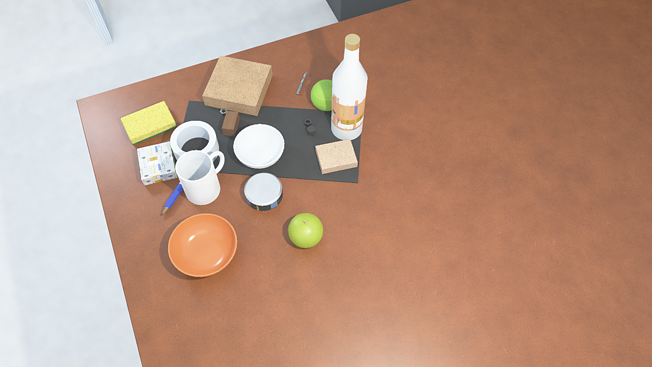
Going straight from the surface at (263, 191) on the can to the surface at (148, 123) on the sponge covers 346 millimeters.
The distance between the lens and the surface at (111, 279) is 2020 millimeters.
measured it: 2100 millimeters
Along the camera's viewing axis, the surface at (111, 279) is 2100 millimeters out.
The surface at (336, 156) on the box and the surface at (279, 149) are 140 millimeters apart.
